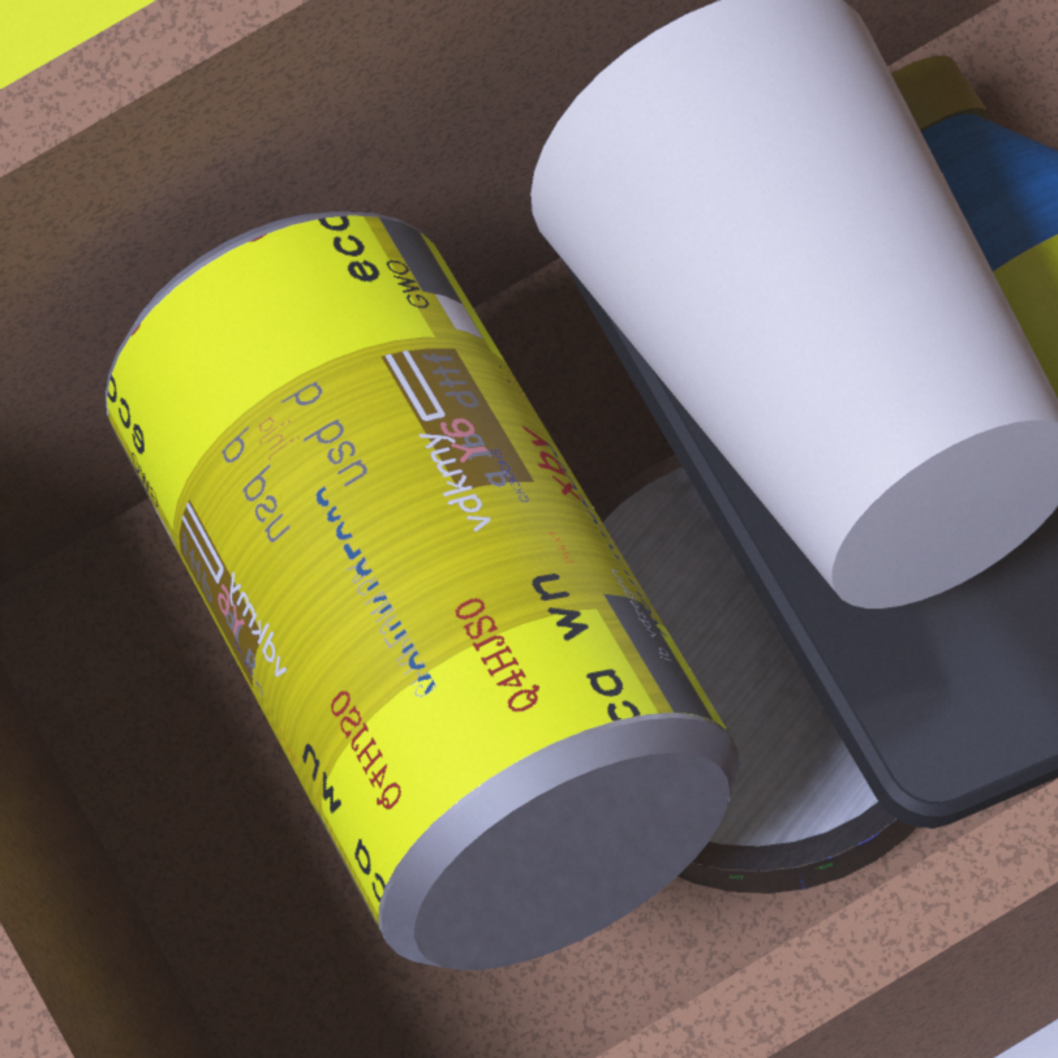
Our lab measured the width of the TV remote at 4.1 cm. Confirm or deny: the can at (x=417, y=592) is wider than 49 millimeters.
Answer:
Yep.
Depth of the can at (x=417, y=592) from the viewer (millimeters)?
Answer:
608
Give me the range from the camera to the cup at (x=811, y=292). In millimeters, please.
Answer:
618
